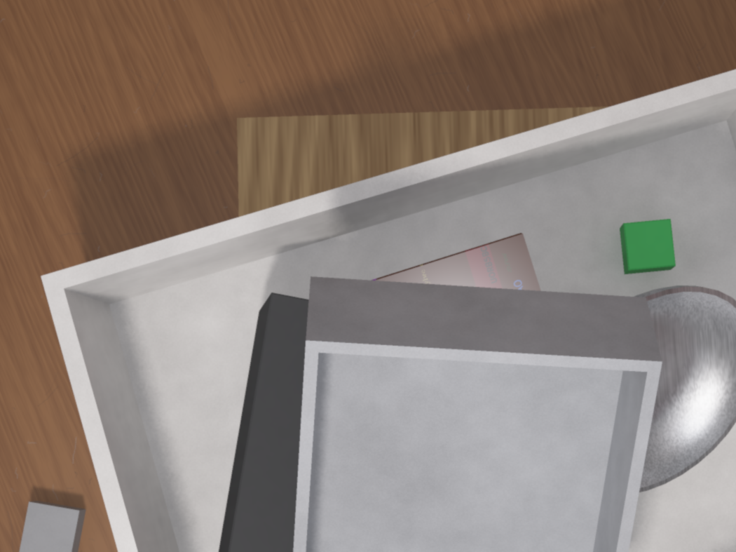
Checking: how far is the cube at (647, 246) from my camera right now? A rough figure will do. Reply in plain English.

About 101 cm.

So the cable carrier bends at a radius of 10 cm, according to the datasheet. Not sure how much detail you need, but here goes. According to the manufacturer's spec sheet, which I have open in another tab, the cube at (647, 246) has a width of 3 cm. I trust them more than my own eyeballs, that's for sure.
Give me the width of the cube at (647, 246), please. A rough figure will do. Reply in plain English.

3 cm wide.

